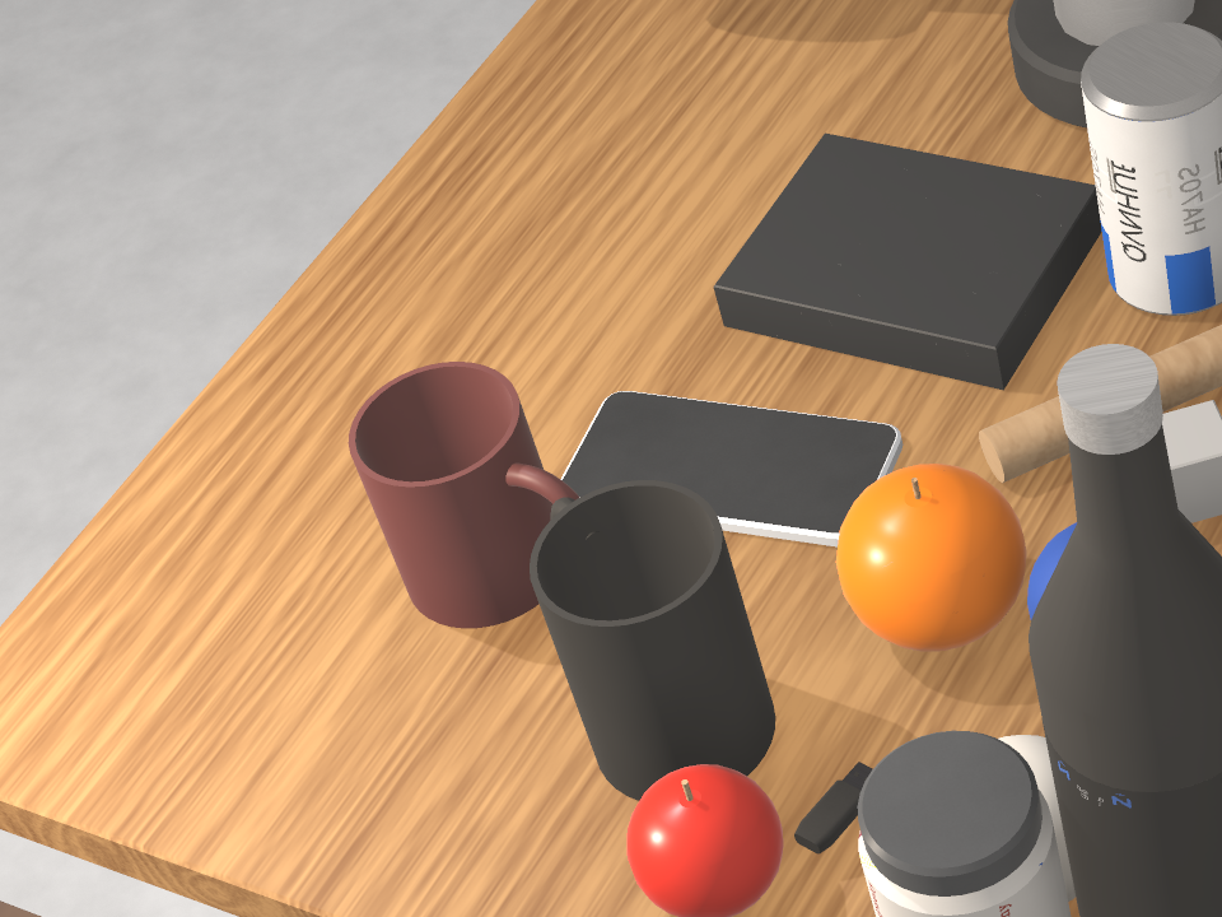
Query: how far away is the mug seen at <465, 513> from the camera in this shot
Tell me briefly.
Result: Roughly 1204 mm from the viewpoint.
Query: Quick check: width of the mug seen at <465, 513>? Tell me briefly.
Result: 75 mm or so.
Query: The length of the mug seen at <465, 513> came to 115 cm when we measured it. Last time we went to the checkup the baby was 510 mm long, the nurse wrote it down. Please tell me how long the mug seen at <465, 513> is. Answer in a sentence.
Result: I think there's been a mix-up: it looks like 115 mm, not 115 cm.
